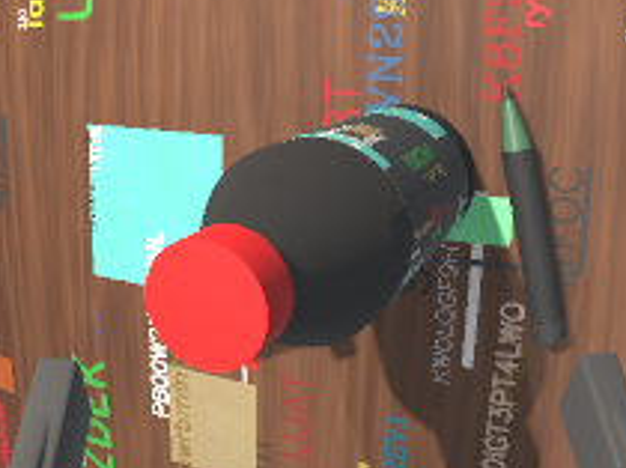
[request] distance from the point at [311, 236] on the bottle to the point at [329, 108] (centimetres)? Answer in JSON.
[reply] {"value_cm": 13.7}
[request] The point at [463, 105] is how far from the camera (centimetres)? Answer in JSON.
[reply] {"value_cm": 28.5}
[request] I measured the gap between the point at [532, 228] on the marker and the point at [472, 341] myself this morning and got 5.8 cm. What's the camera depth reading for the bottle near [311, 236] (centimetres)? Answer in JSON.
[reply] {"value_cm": 17.9}
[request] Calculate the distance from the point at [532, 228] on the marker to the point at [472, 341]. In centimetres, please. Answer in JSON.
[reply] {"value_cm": 5.8}
